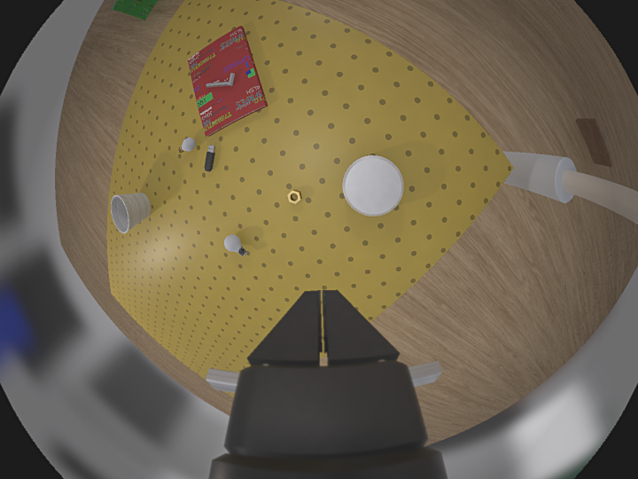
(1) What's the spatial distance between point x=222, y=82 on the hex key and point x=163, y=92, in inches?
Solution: 7 in
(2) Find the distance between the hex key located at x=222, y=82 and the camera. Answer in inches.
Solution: 10.5 in
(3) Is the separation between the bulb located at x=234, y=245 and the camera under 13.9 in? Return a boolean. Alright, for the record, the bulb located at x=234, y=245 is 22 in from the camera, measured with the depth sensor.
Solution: false
